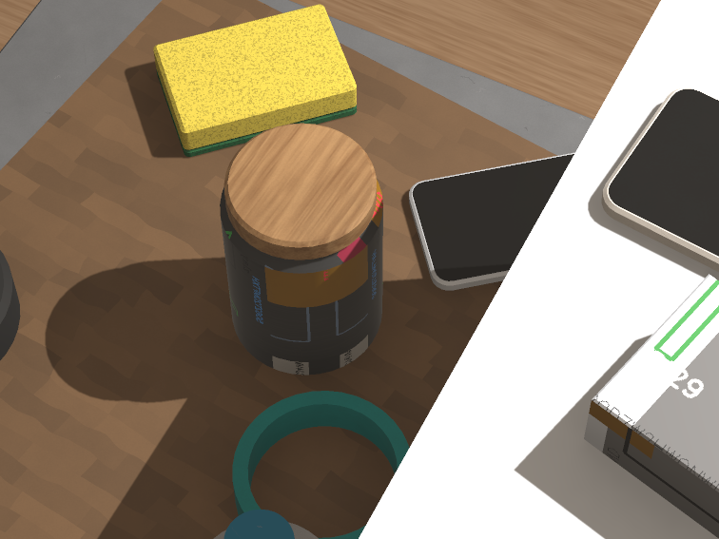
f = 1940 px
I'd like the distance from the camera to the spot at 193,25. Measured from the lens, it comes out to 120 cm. That's 120 cm.
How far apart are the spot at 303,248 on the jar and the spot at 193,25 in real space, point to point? 29 cm
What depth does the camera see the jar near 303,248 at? 95.8 cm.
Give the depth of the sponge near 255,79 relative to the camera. The camera is 114.3 cm from the sponge near 255,79.
